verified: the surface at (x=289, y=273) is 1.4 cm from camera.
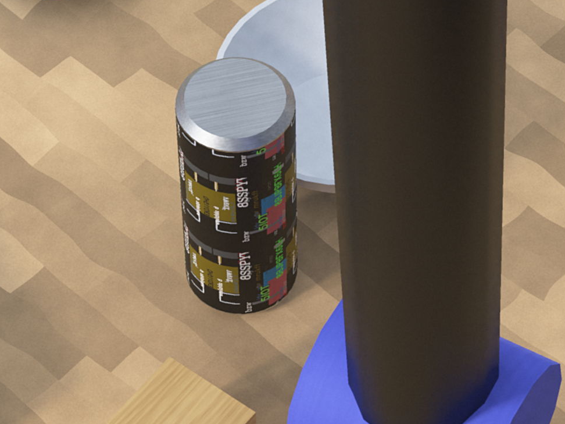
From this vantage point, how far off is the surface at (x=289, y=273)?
Roughly 1.361m. The 1.4 cm figure must have the wrong number or unit.
